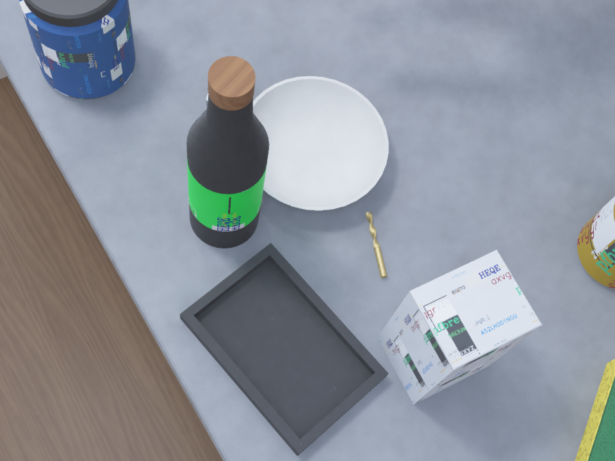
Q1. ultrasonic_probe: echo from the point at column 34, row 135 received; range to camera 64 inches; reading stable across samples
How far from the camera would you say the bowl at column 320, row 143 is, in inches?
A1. 31.5 inches.

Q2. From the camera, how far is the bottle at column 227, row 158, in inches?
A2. 24.2 inches.

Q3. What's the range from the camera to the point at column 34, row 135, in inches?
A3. 64 inches.

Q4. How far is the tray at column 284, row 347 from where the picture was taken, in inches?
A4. 28.7 inches.

